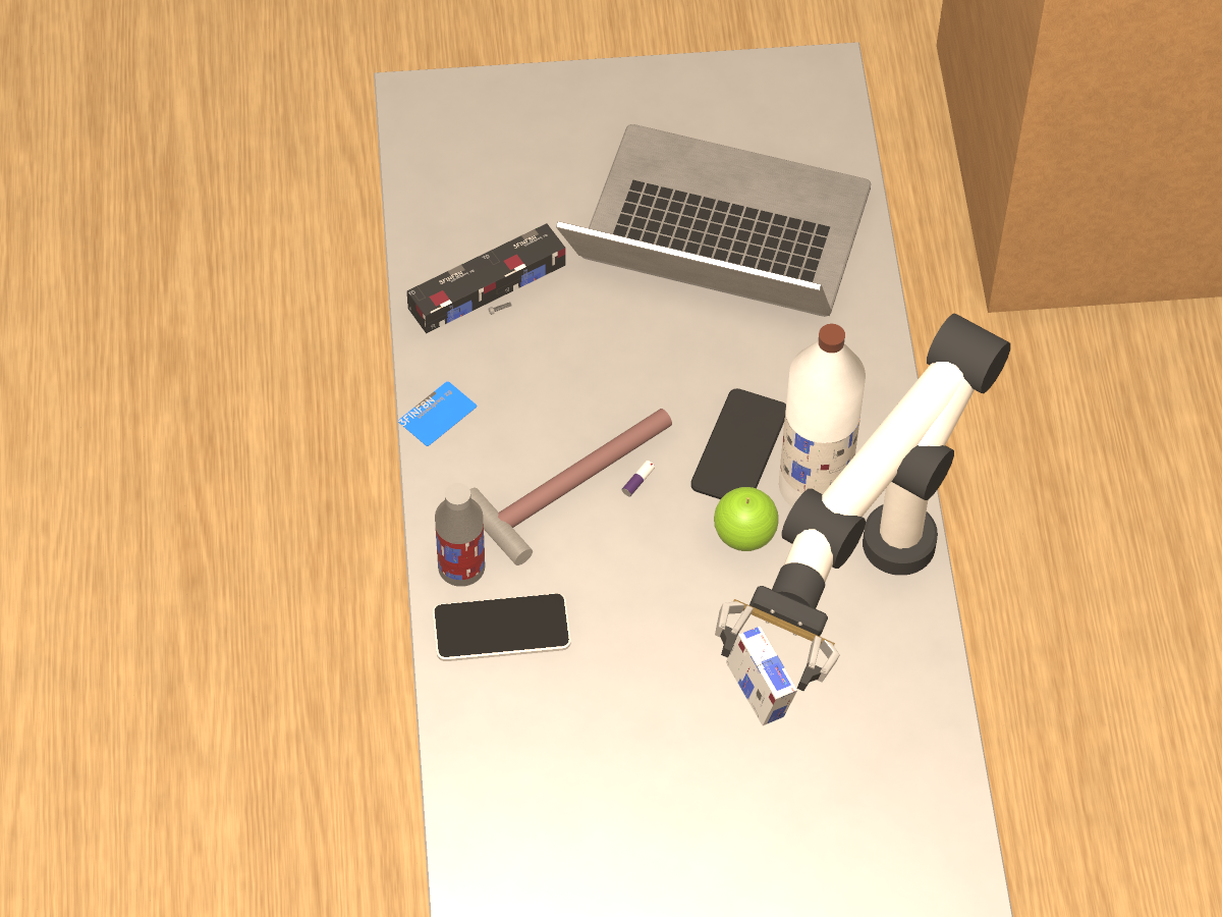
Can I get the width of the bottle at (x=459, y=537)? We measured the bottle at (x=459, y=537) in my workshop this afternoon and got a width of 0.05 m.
0.05 m
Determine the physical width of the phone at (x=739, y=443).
0.07 m
